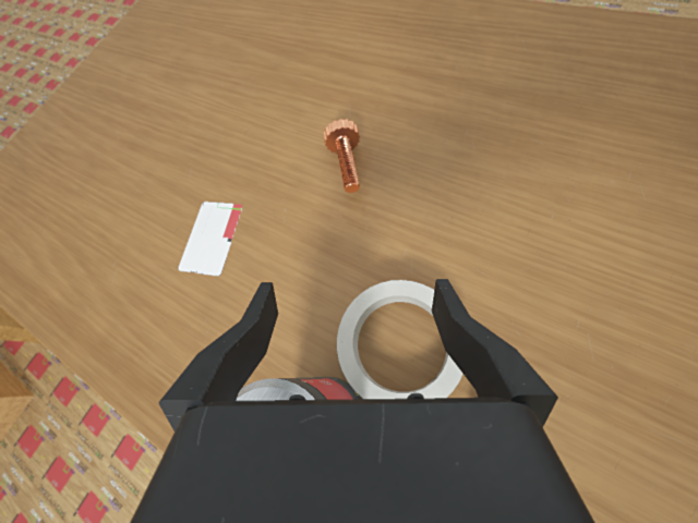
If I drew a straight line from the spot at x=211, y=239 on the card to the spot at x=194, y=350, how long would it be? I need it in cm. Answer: approx. 12 cm
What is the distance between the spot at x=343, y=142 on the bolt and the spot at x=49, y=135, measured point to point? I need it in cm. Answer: approx. 48.5 cm
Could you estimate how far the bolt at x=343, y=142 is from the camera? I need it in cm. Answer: approx. 32.3 cm
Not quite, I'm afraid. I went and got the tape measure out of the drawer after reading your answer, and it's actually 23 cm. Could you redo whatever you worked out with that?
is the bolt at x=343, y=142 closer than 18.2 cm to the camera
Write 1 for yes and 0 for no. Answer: 0
